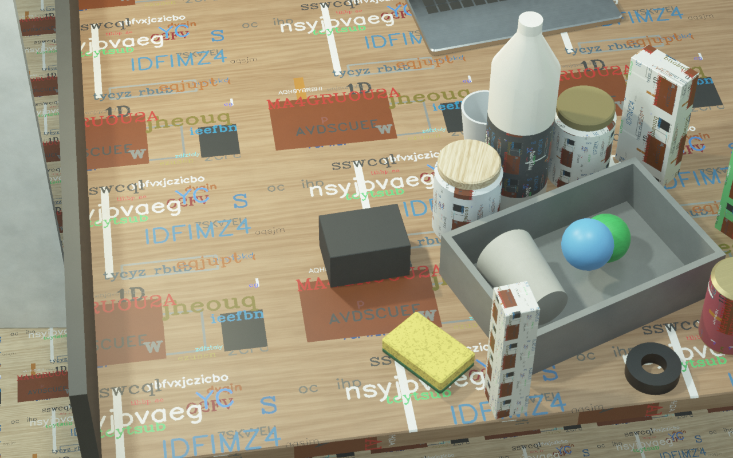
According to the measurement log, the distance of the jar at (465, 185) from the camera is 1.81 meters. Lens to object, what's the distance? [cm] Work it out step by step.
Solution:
Distance from the camera ≈ 181.0 cm (from the question)
So the depth is 181.0 cm.
